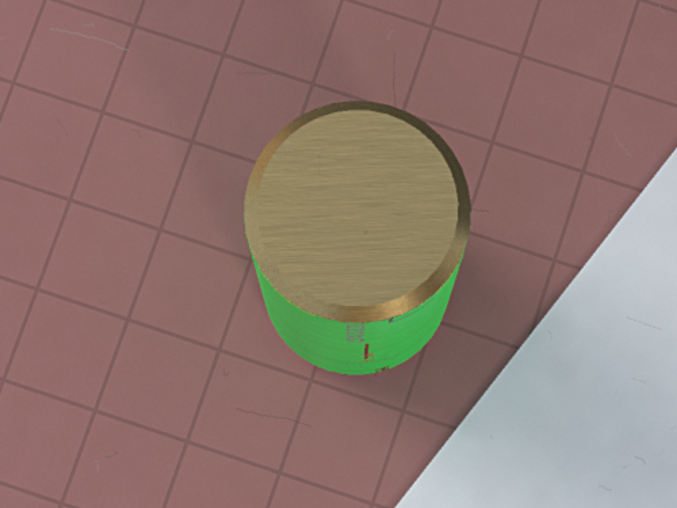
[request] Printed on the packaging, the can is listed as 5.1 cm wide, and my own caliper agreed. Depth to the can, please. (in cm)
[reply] 39.5 cm.
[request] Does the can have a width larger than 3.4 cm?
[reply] Yes.
